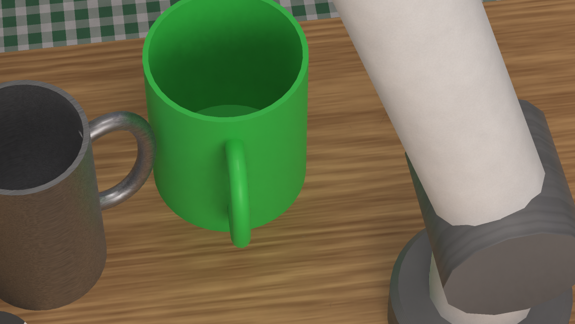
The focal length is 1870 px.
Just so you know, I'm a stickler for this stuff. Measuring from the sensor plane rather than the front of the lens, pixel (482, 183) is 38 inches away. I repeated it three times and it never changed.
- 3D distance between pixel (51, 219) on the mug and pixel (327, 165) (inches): 8.6
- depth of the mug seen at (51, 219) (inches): 42.6
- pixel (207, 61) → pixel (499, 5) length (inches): 8.9
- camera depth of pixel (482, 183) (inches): 38
